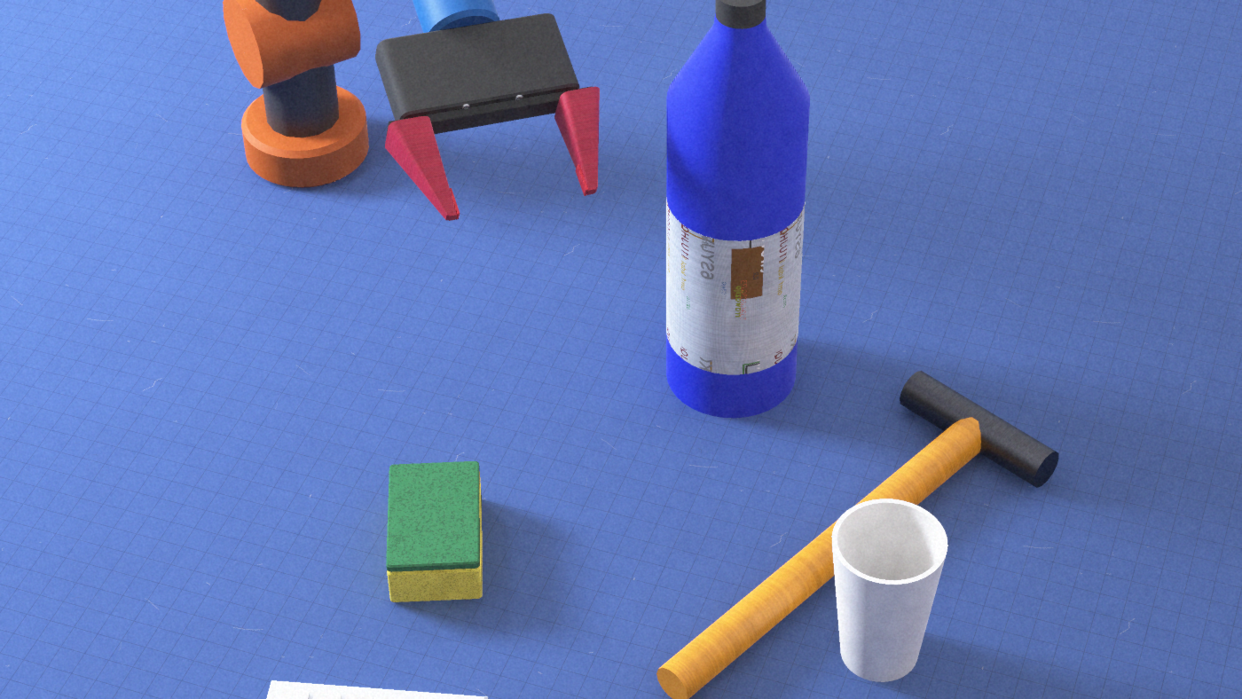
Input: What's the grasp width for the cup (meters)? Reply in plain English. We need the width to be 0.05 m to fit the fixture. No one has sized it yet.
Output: Maybe 0.06 m.
